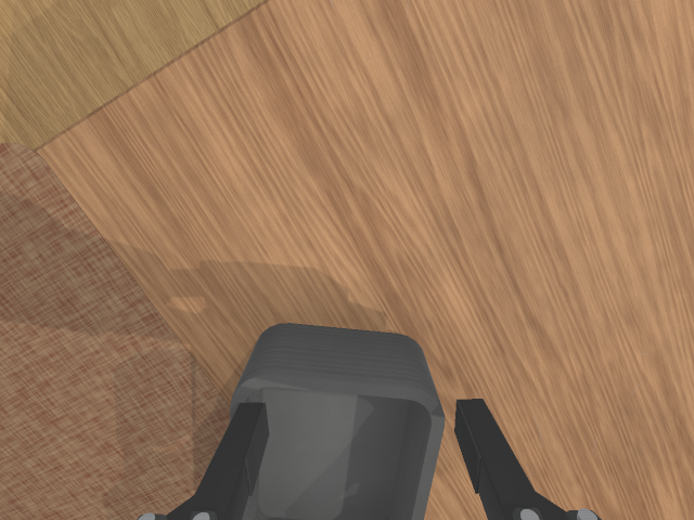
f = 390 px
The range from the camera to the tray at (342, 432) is 22 cm.
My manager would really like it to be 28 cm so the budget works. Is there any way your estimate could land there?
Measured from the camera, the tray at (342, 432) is 22 cm away.
